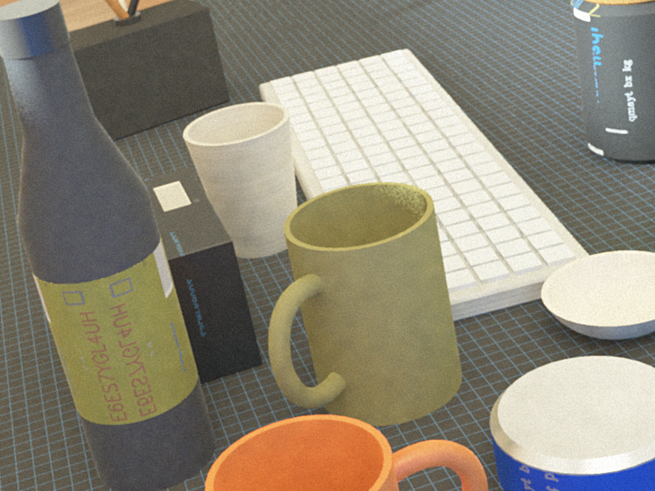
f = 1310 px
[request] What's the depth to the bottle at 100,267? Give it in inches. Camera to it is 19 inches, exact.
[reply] 19 inches
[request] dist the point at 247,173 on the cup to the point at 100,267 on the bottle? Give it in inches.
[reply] 7.8 inches
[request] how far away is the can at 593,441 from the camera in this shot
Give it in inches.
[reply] 17.8 inches
